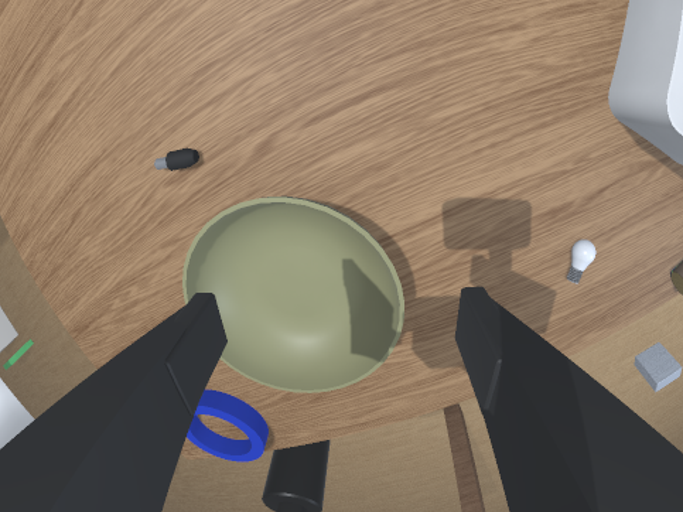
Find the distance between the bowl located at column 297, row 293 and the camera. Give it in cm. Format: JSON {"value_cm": 25.9}
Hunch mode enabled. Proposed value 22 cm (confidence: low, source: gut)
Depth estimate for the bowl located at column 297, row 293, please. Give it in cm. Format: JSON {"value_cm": 25.9}
